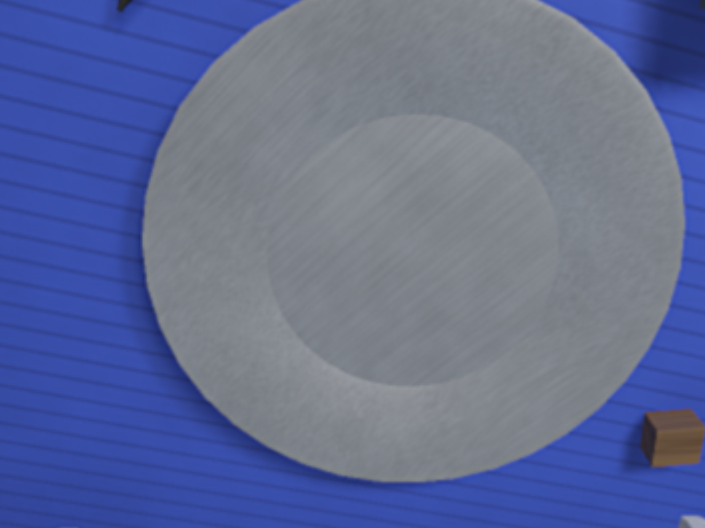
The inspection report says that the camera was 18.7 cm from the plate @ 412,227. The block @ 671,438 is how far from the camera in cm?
20.5 cm
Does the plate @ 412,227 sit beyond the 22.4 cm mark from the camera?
No
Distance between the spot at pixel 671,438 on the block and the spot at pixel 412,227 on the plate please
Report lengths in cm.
11.9 cm
